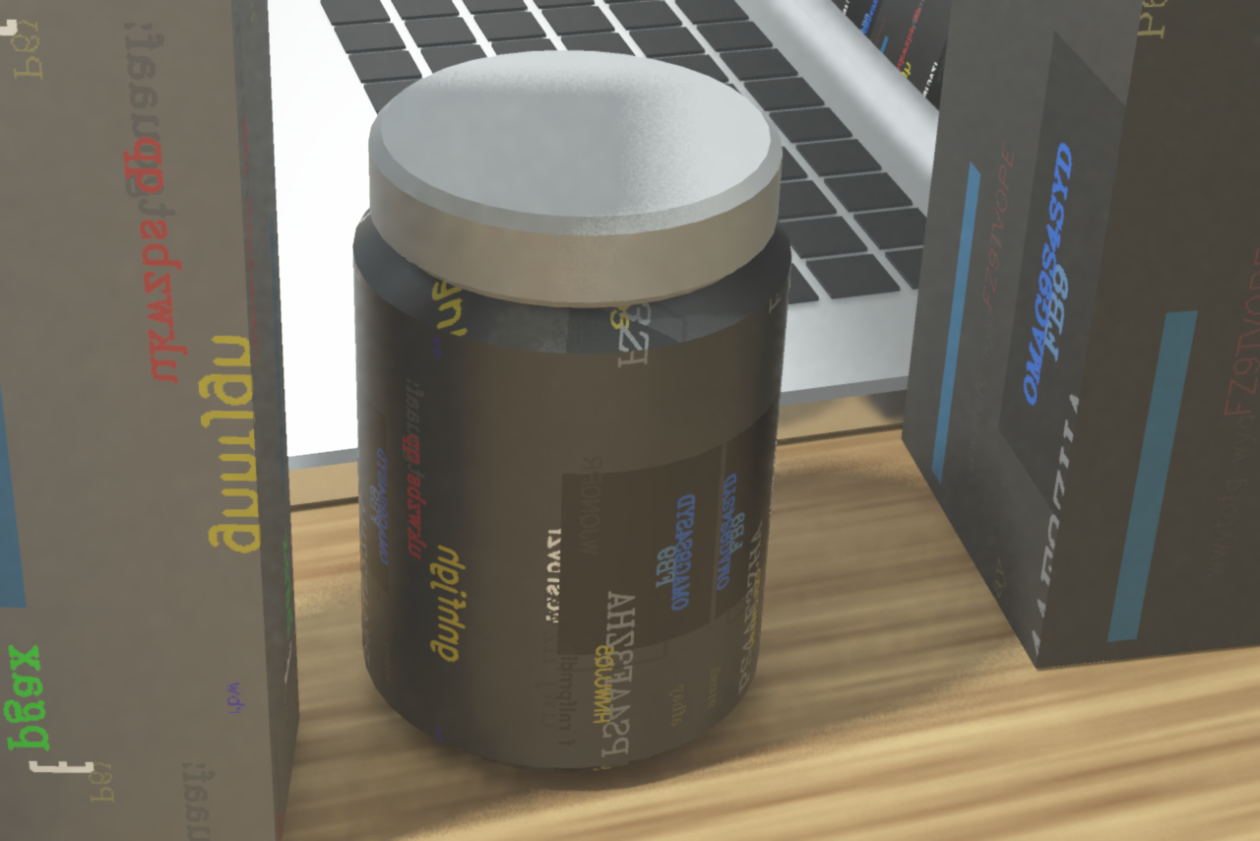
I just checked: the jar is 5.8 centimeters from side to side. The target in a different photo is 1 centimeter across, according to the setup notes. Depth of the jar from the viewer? 30.5 centimeters.
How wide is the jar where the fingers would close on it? 5.8 centimeters.
